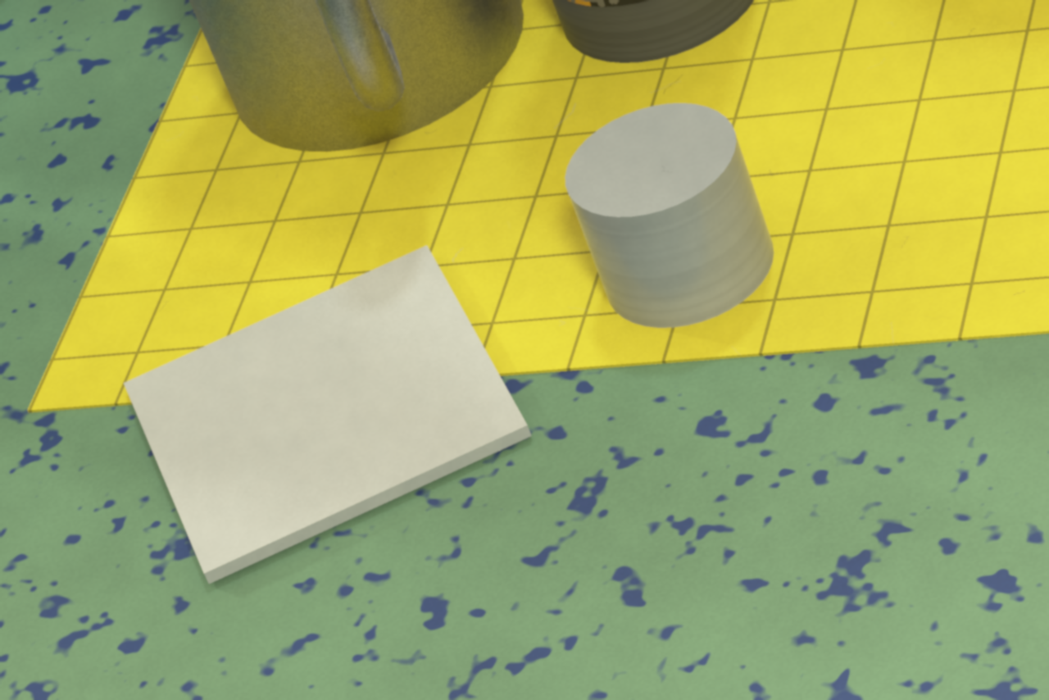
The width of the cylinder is 1.3 inches.
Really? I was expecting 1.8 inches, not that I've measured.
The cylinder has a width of 1.3 inches.
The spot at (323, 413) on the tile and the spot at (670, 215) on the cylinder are 3.2 inches apart.
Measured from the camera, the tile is 31.6 inches away.
